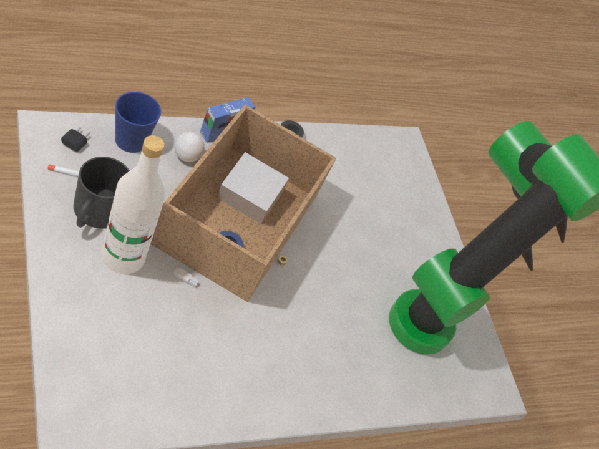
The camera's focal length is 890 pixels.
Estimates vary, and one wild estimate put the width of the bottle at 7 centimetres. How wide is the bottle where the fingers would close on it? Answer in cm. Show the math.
Distance ≈ 138.5 cm
Edges: (114, 198), (160, 210)
Size in the image = √((160 − 114)² + (210 − 198)²) = 48 px
Physical size = distance × size in the image ÷ focal length = 138.5 × 48 ÷ 890 = 7.5 cm
